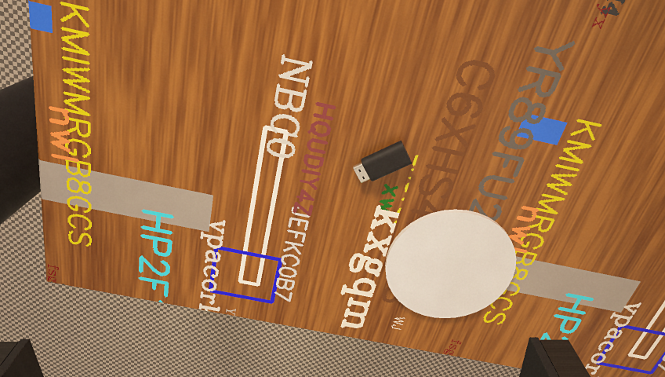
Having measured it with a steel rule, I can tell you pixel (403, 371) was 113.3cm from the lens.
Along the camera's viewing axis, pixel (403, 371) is 113.3cm out.
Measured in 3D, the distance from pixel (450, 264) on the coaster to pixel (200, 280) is 15.5cm.
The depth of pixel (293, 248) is 29.2cm.
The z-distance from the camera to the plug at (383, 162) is 25.6cm.
